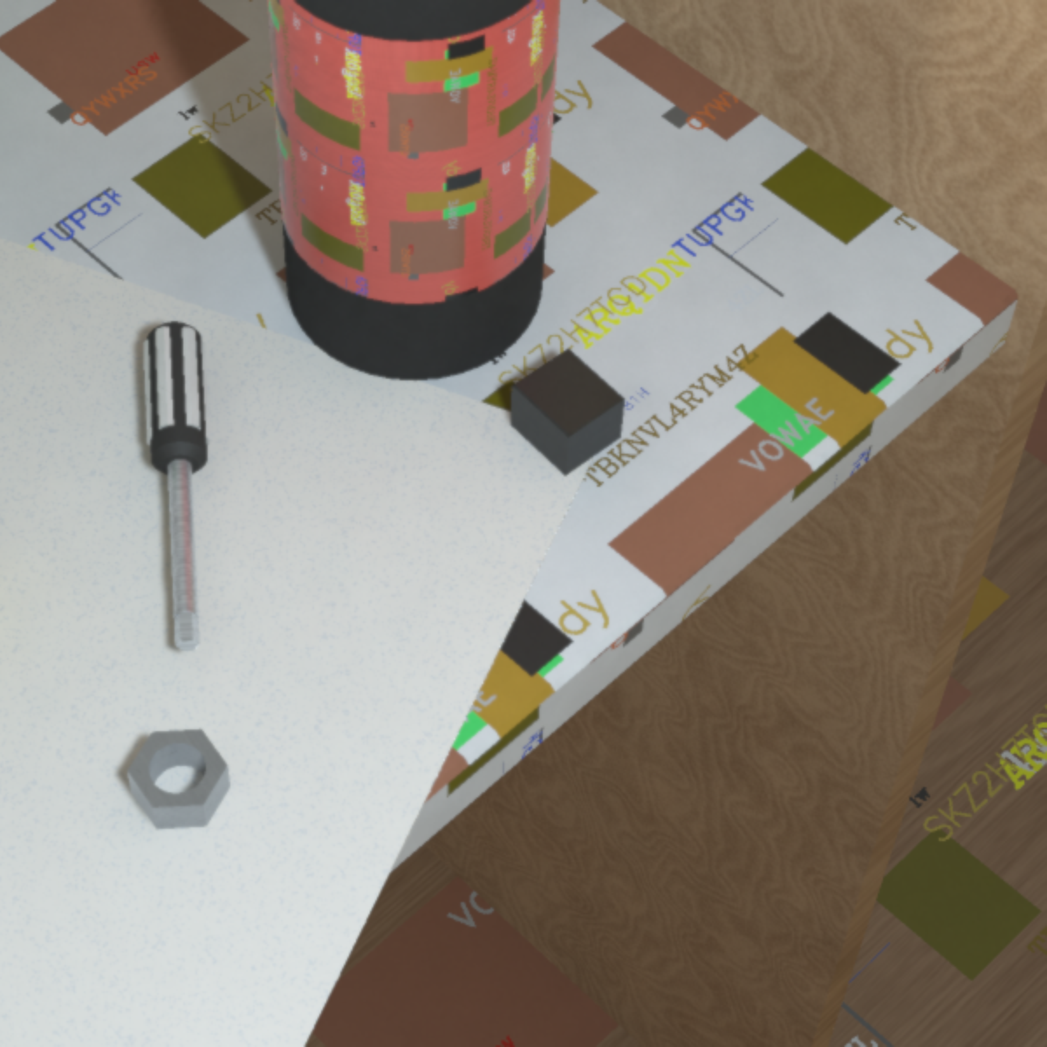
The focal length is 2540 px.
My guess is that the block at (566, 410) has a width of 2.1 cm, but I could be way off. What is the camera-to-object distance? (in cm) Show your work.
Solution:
Physical size ≈ 3.4 cm
Edges: (529, 376), (605, 447)
Size in the image = sqrt((605 - 529)^2 + (447 - 376)^2) = 104 px
Depth = focal length * physical size / size in the image = 2540 * 3.4 / 104 = 83.0 cm
